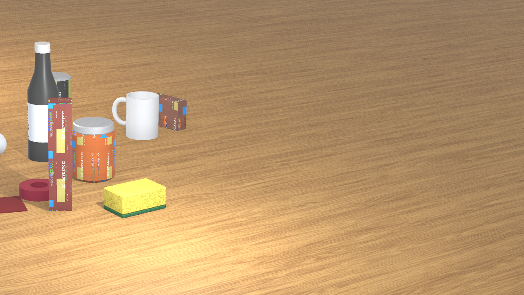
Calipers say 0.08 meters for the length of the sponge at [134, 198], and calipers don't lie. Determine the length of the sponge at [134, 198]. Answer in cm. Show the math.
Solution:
True size = 8.0 cm (from the question)
So the length is 8.0 cm.
